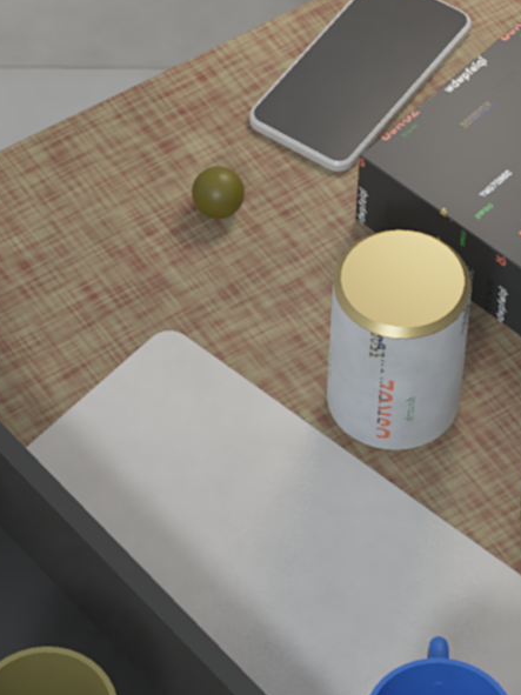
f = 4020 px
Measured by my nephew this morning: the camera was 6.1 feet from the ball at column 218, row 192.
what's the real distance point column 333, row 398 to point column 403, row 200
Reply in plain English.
The vector from point column 333, row 398 to point column 403, row 200 has a length of 0.3 feet.
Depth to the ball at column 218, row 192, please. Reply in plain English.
The camera sees the ball at column 218, row 192 at a depth of 6.1 feet.
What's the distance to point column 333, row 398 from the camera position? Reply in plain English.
The camera sees point column 333, row 398 at a depth of 5.9 feet.
